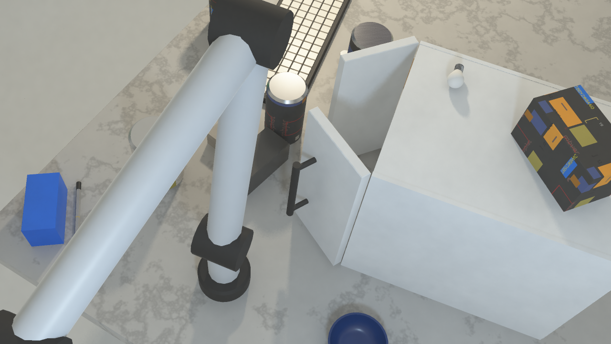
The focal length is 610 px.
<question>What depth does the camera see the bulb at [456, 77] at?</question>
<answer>782 millimeters</answer>
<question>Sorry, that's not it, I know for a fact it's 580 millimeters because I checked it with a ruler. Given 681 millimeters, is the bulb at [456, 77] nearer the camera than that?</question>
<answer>yep</answer>
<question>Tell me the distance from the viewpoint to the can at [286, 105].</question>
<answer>701 millimeters</answer>
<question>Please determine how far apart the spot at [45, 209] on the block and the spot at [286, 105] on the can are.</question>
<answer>288 millimeters</answer>
